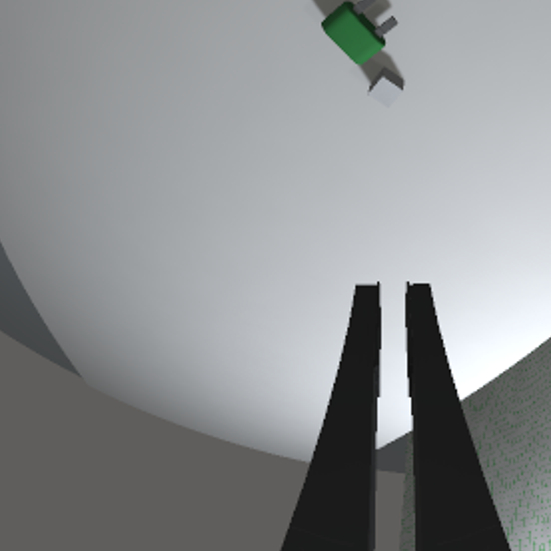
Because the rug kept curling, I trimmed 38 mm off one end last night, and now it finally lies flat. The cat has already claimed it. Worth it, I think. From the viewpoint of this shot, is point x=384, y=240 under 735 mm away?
Yes
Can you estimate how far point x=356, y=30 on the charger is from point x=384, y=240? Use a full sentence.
A string stretched from point x=356, y=30 on the charger to point x=384, y=240 would measure 224 mm.
